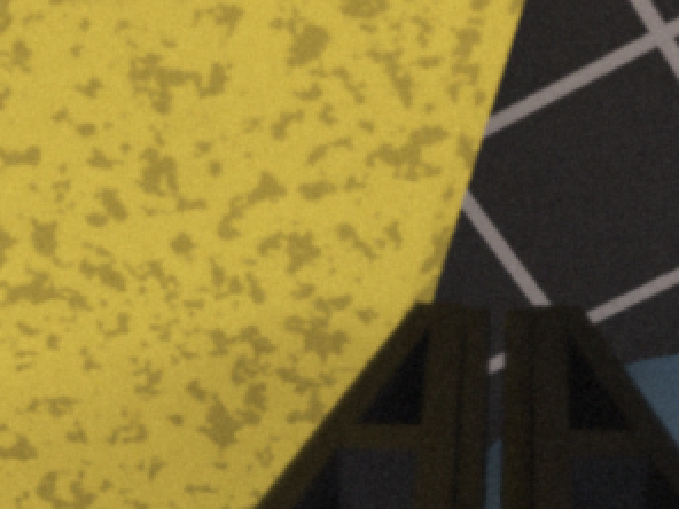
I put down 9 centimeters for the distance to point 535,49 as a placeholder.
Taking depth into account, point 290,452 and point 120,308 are 2 centimeters apart.
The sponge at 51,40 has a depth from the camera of 12 centimeters.
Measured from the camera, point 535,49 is 16 centimeters away.
